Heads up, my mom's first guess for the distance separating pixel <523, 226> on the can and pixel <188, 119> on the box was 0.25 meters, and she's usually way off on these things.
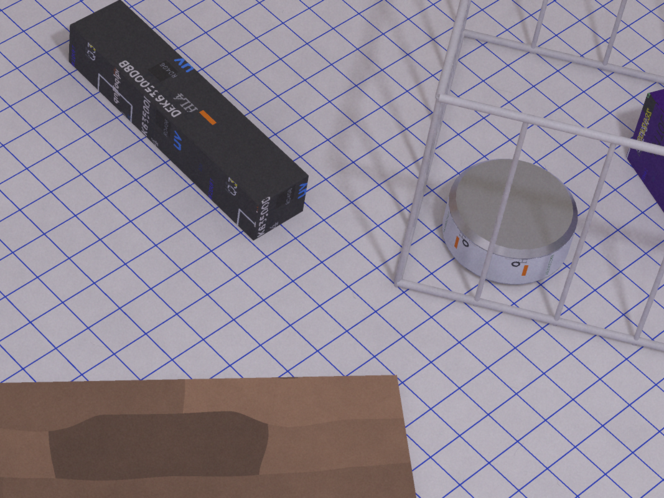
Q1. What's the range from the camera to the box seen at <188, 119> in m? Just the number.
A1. 1.39

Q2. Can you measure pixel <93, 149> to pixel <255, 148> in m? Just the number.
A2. 0.11

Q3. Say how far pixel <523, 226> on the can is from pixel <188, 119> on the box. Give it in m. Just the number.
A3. 0.23

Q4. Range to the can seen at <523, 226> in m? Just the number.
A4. 1.37

